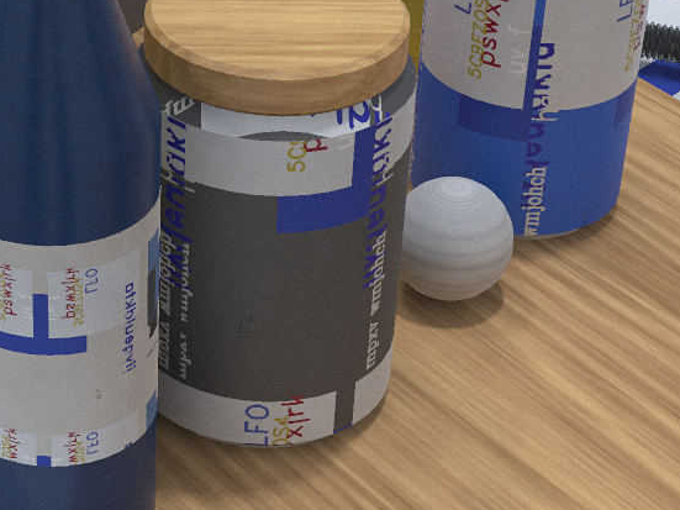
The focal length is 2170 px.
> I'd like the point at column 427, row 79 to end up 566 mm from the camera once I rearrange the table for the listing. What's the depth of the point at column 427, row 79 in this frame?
780 mm
